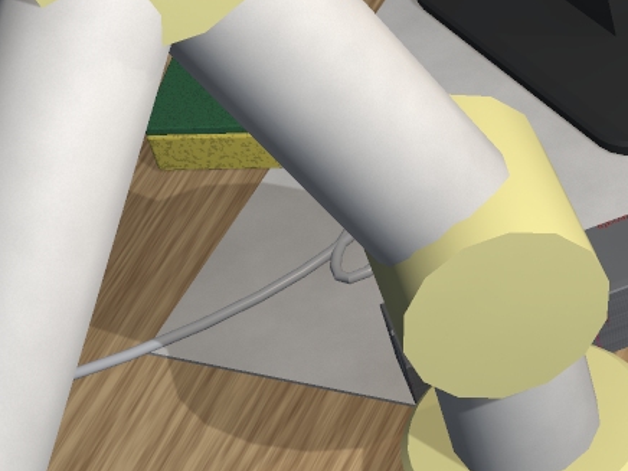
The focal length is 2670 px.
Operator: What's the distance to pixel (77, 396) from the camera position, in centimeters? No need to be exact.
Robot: 133 cm.
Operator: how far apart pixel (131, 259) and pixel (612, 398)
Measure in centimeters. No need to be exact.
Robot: 31 cm.
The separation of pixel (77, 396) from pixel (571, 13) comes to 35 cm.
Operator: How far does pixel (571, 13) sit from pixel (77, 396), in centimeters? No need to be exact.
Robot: 35 cm.
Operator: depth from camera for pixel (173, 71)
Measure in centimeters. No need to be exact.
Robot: 148 cm.
